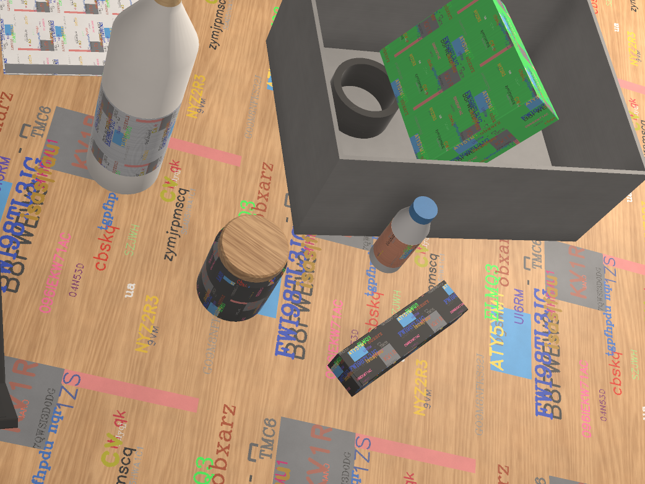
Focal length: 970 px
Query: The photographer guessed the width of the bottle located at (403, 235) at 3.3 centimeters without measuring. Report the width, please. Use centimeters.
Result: 4.3
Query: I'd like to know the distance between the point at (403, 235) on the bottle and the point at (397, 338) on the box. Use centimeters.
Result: 11.9
